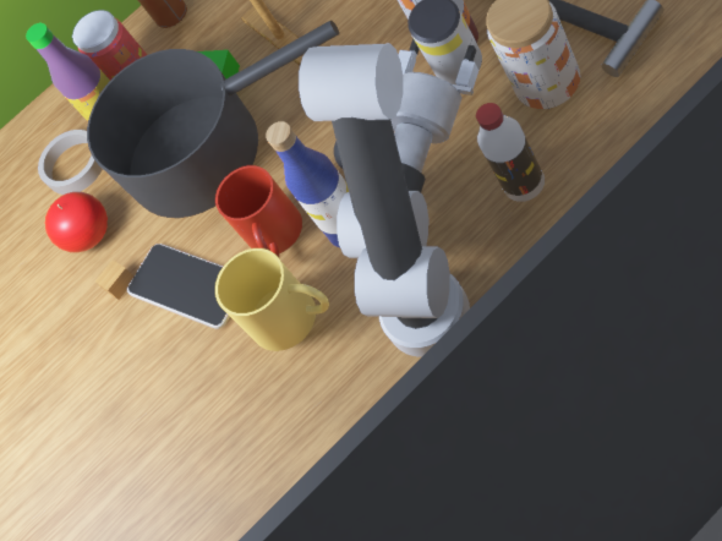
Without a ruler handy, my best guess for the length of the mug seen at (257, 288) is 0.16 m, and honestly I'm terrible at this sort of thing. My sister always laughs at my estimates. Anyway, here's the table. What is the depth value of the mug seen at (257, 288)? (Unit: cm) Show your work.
Real size ~ 12.9 cm
Endpoints: (224, 265), (307, 332)
Size in the image = sqrt((307 - 224)**2 + (332 - 265)**2) = 107 px
Focal length ~ 1400 px
Distance from the camera = focal length * real size / size in the image = 1400 * 12.9 / 107 = 168.8 cm
